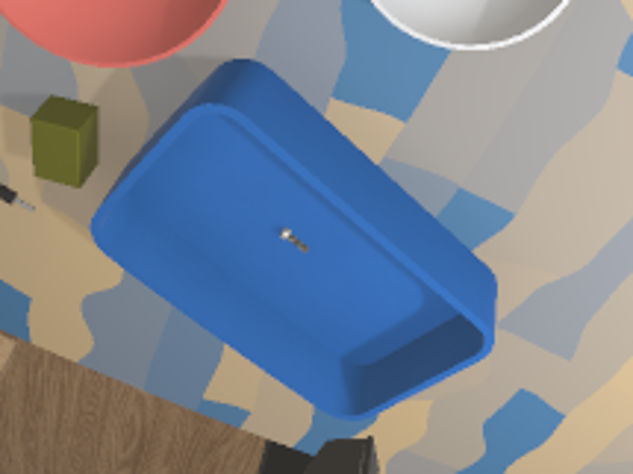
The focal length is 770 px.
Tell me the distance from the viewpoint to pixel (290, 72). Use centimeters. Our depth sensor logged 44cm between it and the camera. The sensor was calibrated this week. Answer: You said it's 44cm.
